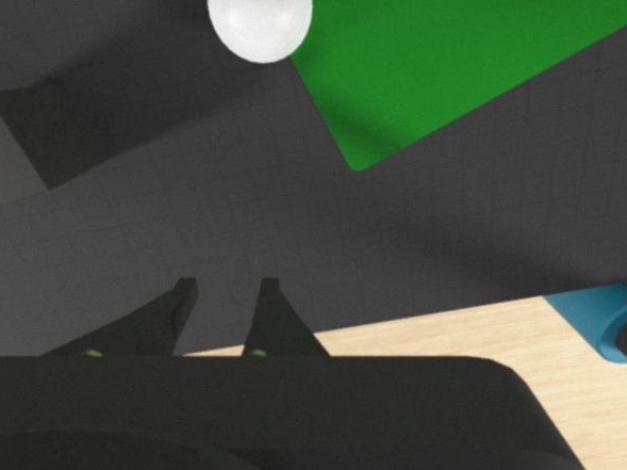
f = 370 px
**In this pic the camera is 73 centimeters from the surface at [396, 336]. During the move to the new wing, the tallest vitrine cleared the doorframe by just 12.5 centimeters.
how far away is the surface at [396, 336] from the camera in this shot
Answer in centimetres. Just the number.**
73

